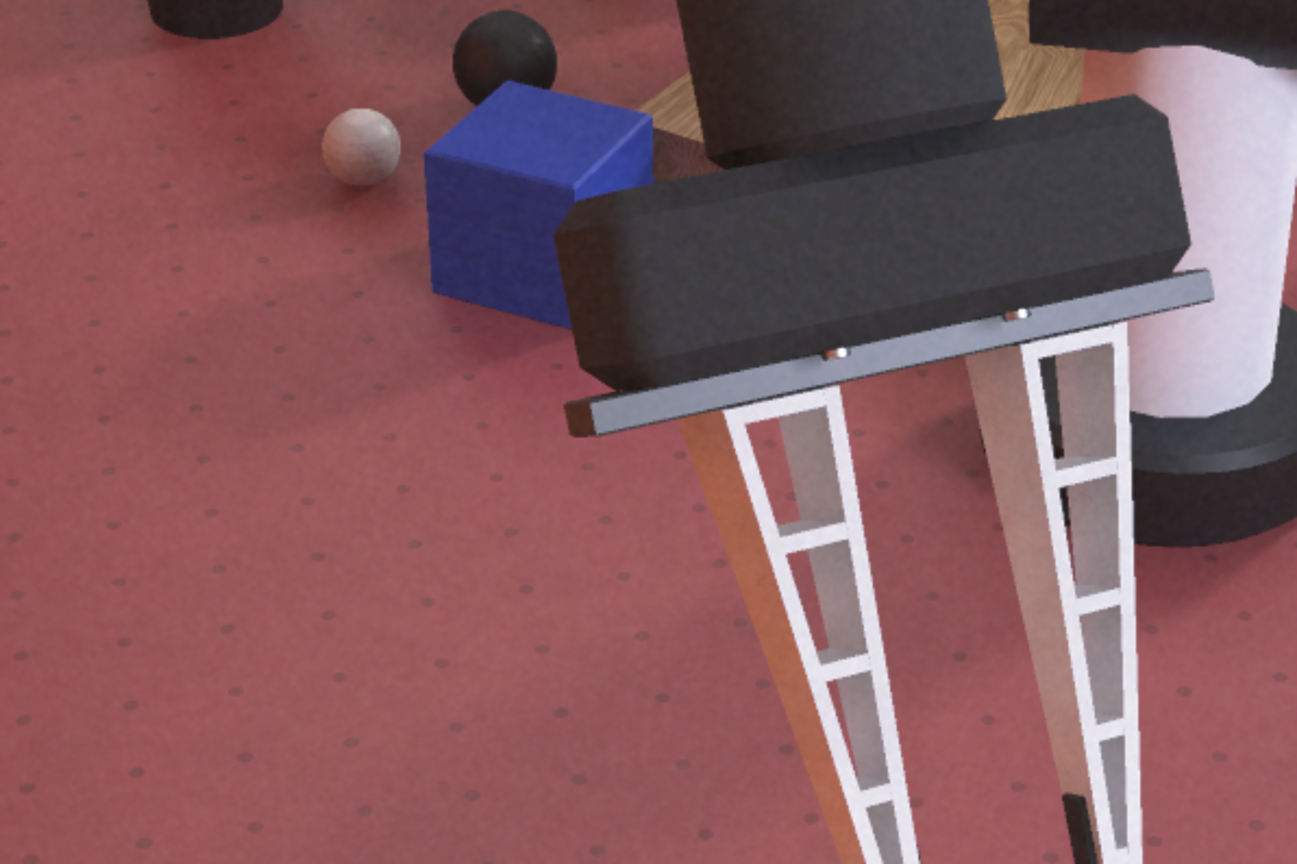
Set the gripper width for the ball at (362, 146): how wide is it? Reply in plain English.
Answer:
Probably around 3 cm.
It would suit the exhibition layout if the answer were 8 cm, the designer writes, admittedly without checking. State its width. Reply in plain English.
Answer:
About 3 cm.
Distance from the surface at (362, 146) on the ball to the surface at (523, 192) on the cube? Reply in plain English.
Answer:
Around 11 cm.
